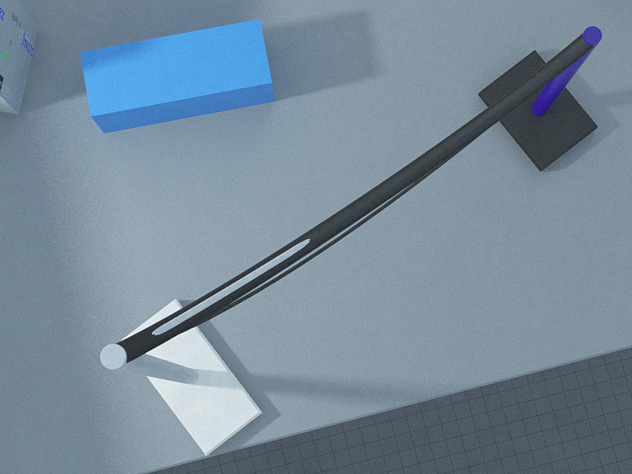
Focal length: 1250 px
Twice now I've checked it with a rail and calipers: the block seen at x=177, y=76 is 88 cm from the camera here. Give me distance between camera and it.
88 cm

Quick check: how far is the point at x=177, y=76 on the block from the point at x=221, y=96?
around 3.4 cm

